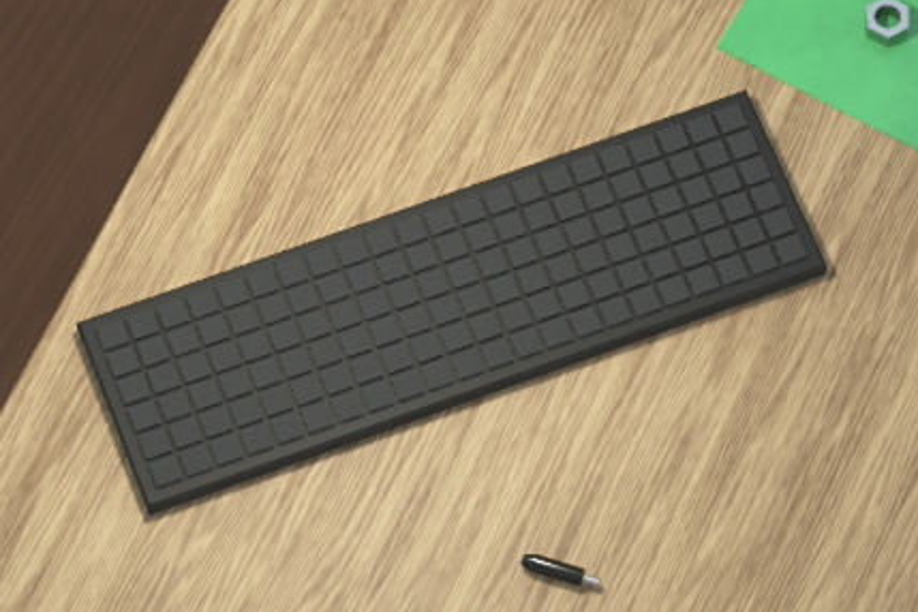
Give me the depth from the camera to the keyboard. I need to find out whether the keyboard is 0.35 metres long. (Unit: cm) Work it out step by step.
Physical span ~ 43.4 cm
Edge pixels: (112, 419), (787, 179)
Span in the image = sqrt((787 - 112)**2 + (419 - 179)**2) = 716 px
Focal length ~ 4910 px
Depth = focal length * physical span / span in the image = 4910 * 43.4 / 716 = 297.6 cm
